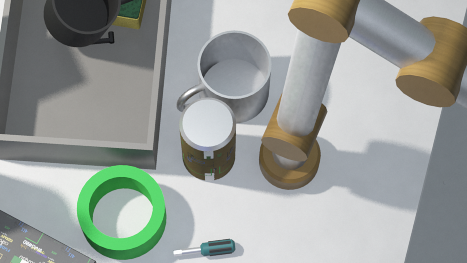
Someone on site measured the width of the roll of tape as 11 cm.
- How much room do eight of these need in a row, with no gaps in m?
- 0.88 m
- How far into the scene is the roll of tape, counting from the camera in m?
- roughly 1.6 m
